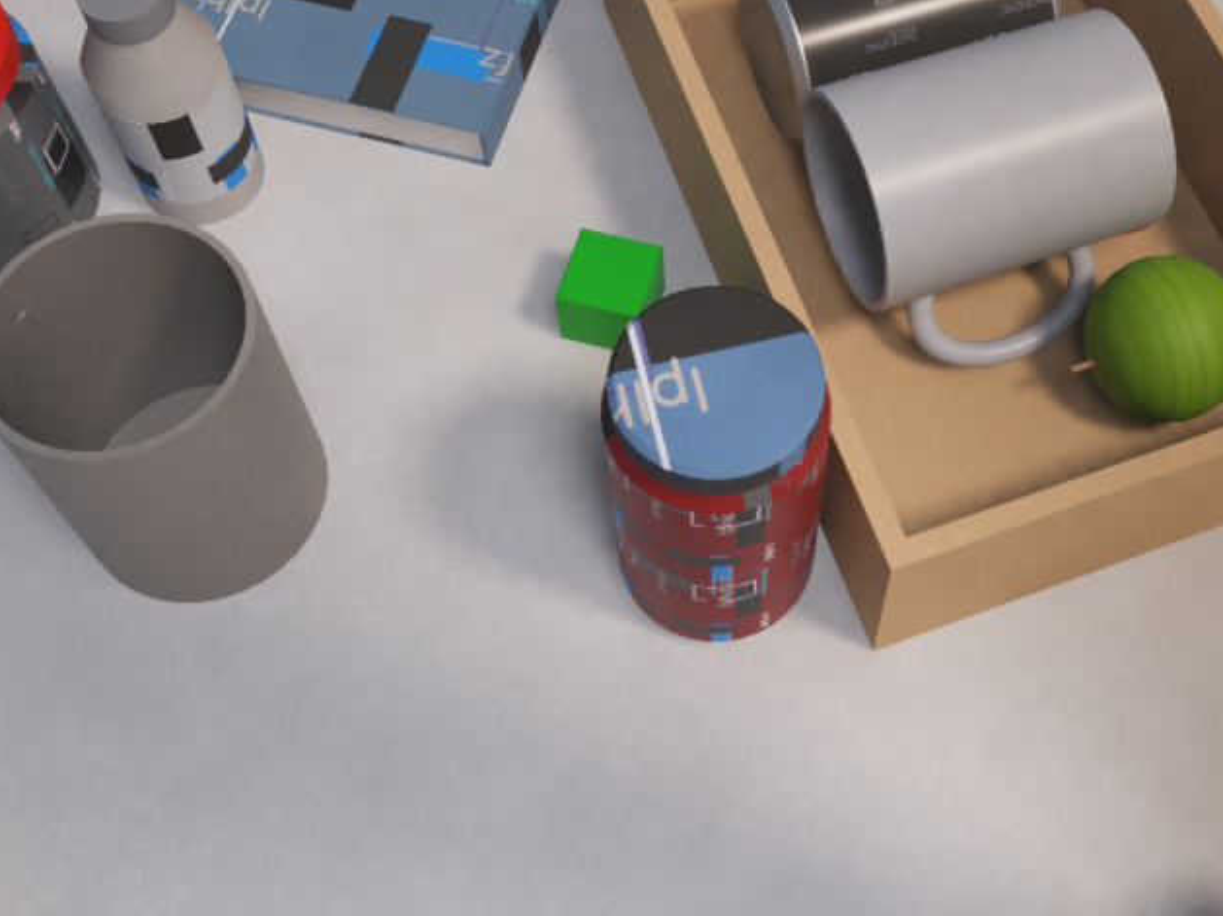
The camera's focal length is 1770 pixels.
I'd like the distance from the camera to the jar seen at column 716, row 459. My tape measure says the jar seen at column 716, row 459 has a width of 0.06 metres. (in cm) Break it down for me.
Real span = 6.0 cm (your figure)
Edges: (607, 463), (825, 463)
Span in pixels = 825 - 607 = 218 px
Distance from the camera = focal length * real span / span in pixels = 1770 * 6.0 / 218 = 48.7 cm
